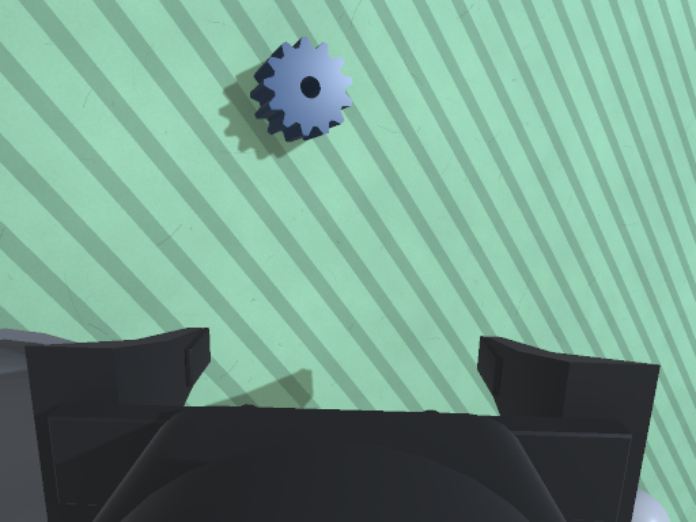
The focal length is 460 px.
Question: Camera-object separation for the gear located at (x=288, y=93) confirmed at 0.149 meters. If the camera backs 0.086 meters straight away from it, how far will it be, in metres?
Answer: 0.235 meters.

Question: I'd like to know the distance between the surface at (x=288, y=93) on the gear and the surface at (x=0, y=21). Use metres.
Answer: Approximately 0.084 meters.

